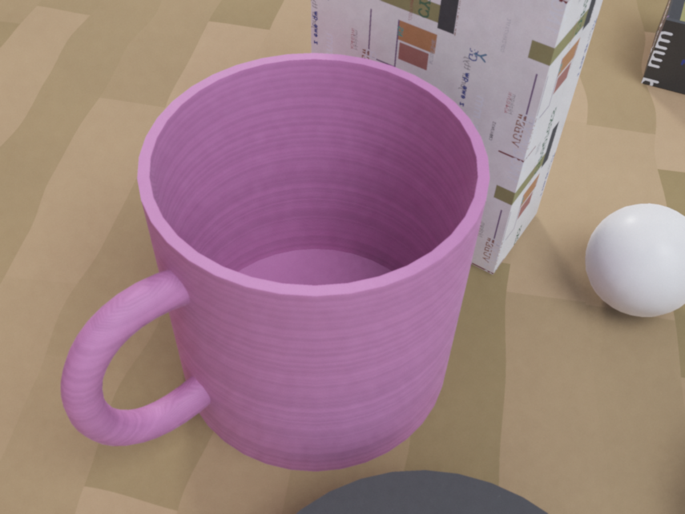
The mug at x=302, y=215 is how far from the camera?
0.282 metres.
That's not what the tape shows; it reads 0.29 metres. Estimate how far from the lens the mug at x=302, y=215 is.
0.29 metres.
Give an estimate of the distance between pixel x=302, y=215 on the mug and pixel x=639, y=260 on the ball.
0.119 metres.
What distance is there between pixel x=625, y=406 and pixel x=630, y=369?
0.016 metres.
